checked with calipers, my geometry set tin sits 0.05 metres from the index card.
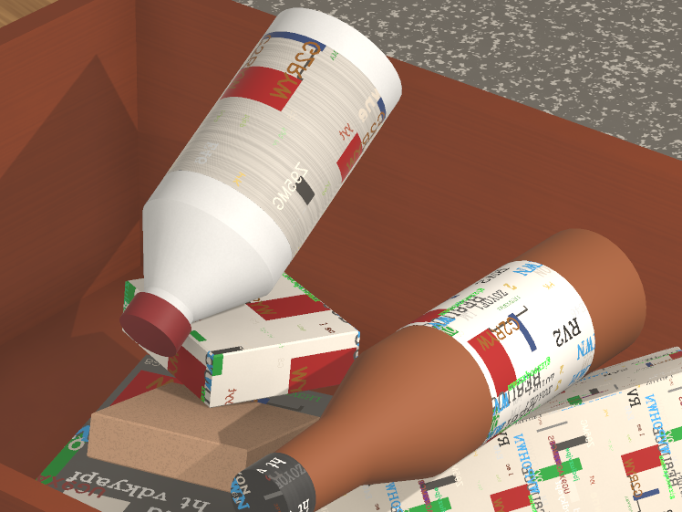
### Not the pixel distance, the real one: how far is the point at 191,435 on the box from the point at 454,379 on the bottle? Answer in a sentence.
My estimate is 0.14 metres.

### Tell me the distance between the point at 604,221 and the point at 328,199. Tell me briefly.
Around 0.13 metres.

